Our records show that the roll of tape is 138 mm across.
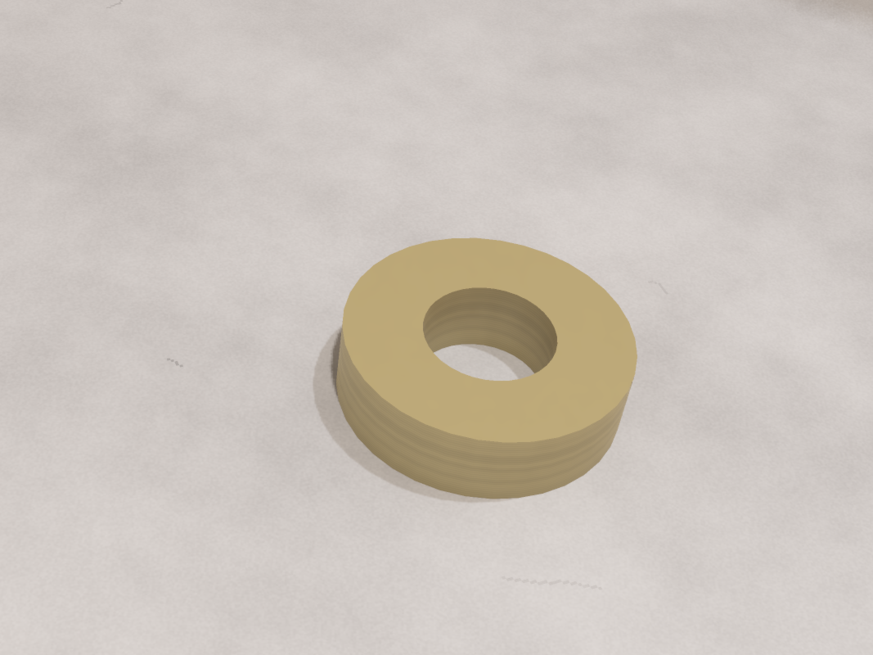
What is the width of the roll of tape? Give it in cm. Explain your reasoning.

Physical size ≈ 13.8 cm, as given
Answer: 13.8 cm
